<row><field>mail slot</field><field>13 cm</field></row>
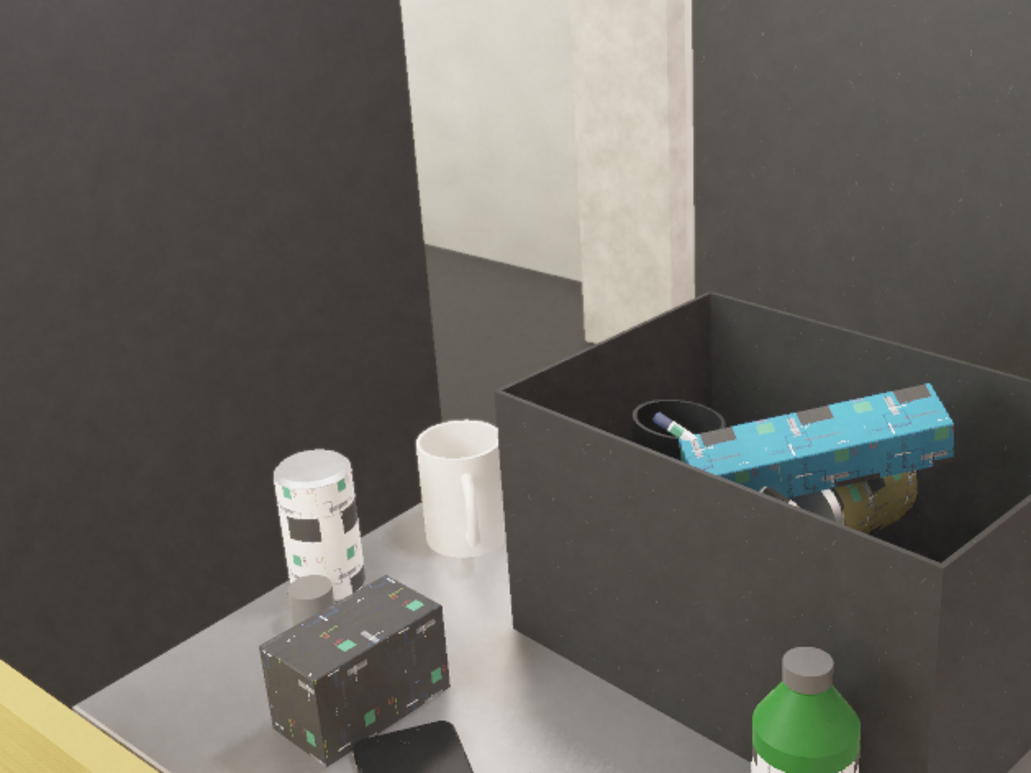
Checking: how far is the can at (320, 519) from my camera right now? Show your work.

Actual size: about 11.0 cm
Edges: (309, 450), (326, 577)
Apparent size = sqrt((326 - 309)^2 + (577 - 450)^2) = 128 px
Focal length: about 1360 px
Distance = focal length * actual size / apparent size = 1360 * 11.0 / 128 = 116.9 cm
